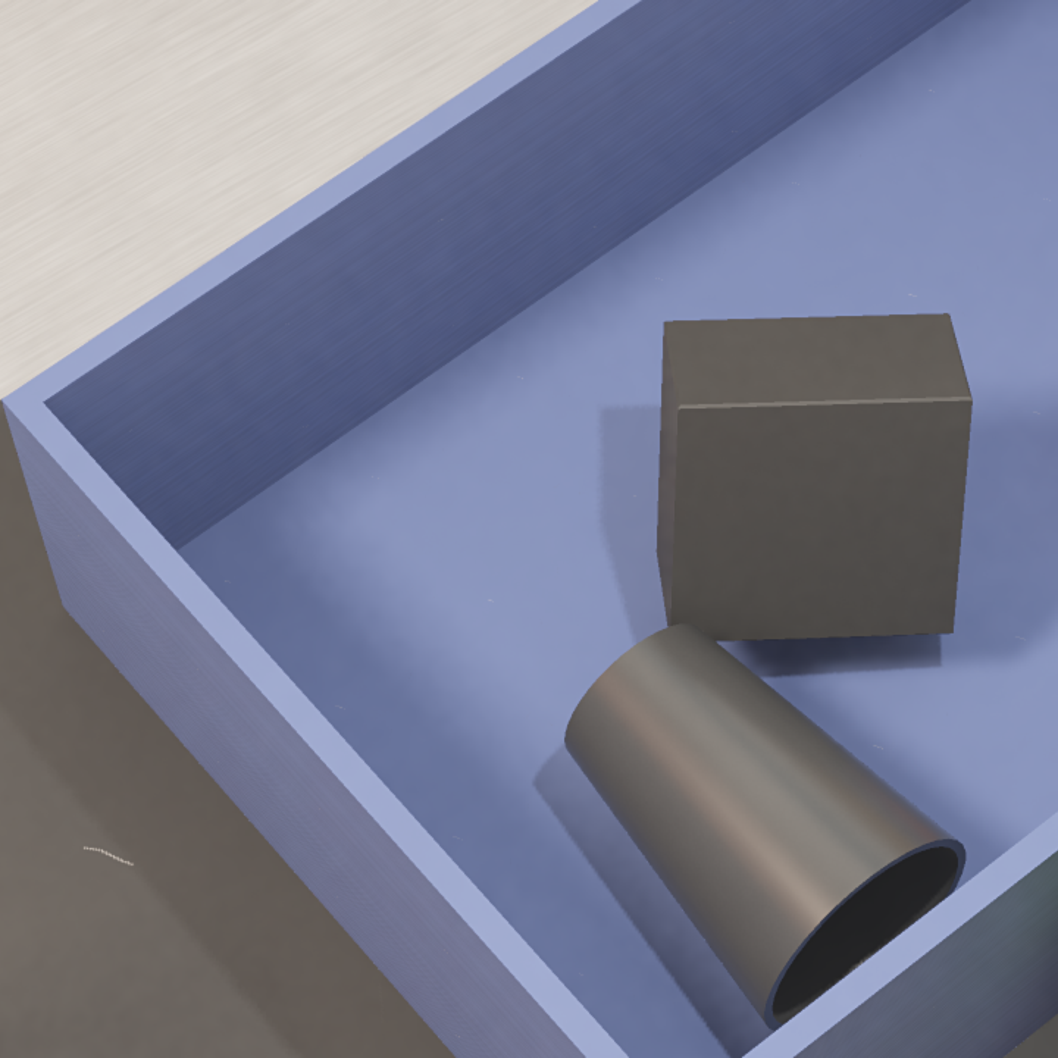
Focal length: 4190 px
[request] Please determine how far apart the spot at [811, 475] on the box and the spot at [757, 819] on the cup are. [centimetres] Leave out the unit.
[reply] 10.4
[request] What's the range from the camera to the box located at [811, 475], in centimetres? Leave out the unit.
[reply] 121.1
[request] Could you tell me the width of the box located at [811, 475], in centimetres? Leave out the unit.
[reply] 8.9
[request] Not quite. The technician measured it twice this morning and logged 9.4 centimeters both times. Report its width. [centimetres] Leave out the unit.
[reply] 9.4
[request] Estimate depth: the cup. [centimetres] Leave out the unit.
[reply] 123.7
